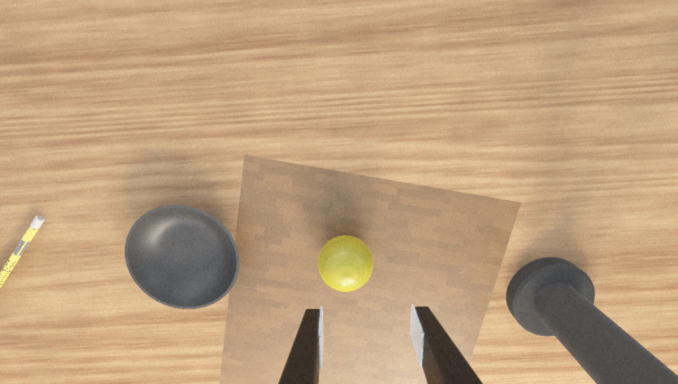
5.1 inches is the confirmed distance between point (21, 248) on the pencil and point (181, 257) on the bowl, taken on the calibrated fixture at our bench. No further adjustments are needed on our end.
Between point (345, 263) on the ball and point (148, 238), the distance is 6.4 inches.
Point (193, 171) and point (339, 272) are 5.5 inches apart.
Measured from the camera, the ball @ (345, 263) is 10.5 inches away.
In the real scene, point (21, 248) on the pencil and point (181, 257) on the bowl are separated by 5.1 inches, point to point.
